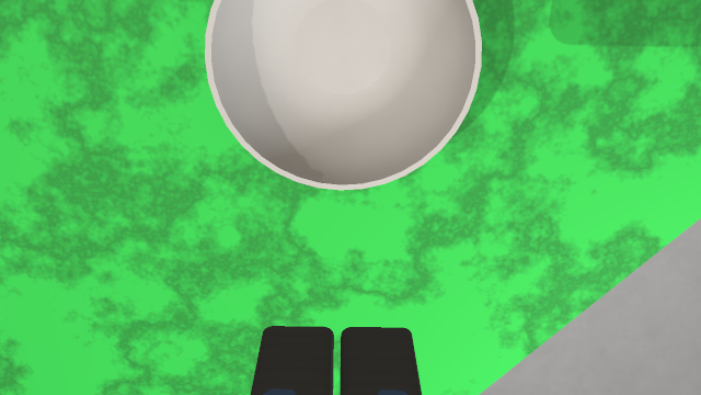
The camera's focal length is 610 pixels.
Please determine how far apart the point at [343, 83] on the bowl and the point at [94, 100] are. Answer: ~14.1cm
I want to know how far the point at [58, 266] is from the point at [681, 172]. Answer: ~39cm
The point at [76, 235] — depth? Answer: ~38.1cm
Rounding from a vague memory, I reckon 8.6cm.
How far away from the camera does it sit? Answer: ~38.1cm
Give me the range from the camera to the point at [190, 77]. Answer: ~34.3cm
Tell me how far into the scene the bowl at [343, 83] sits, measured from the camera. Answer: ~34.2cm
